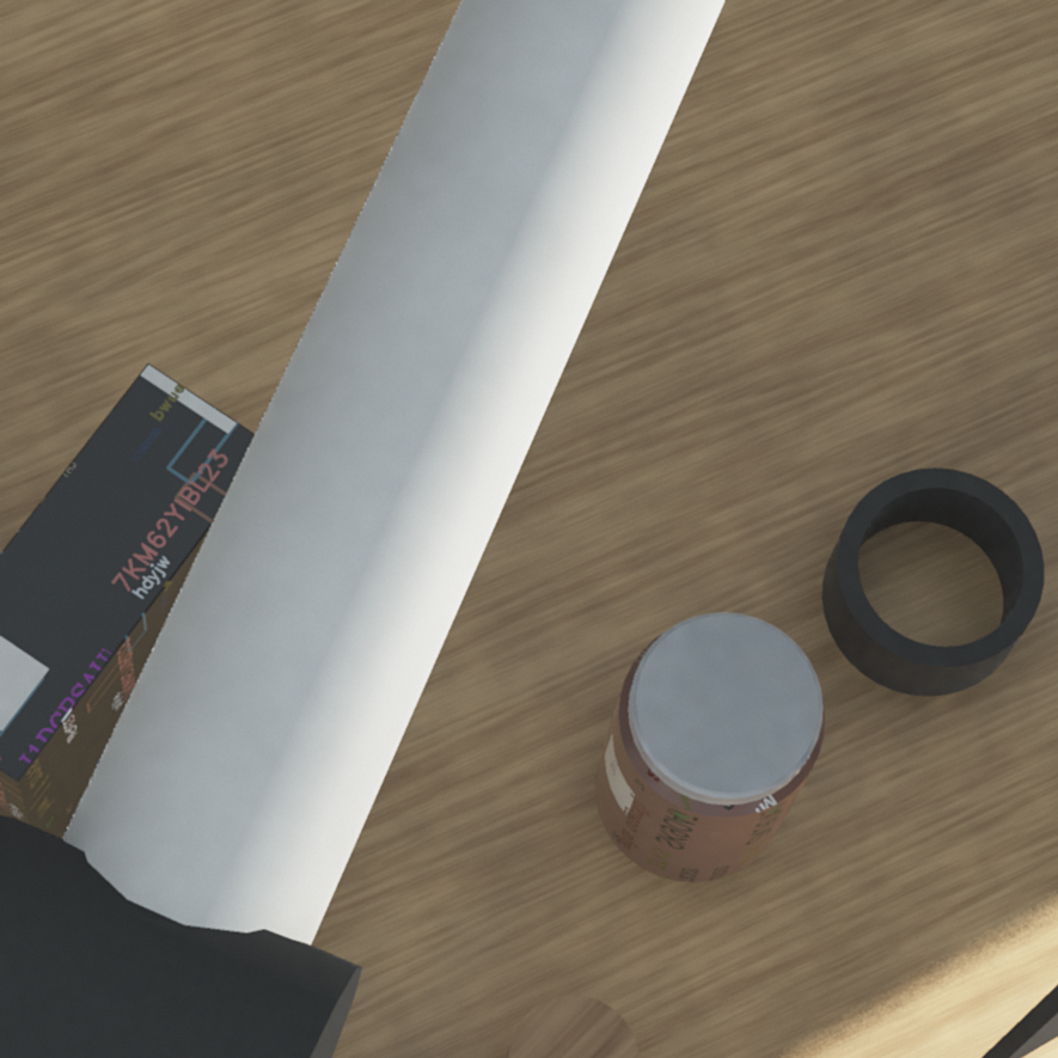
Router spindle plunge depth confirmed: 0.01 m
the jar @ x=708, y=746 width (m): 0.08
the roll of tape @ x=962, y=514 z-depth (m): 1.65
